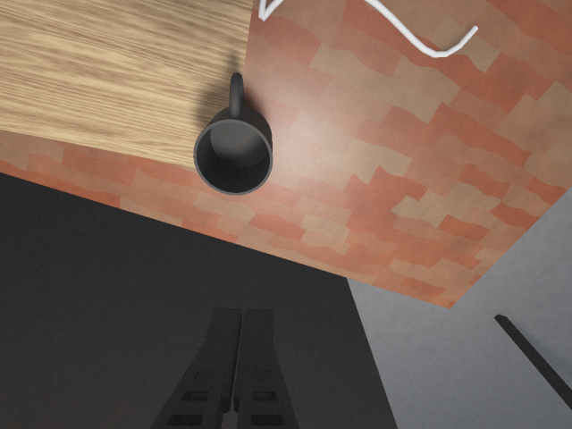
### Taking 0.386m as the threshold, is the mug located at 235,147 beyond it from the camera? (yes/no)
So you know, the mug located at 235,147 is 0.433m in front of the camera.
Yes.

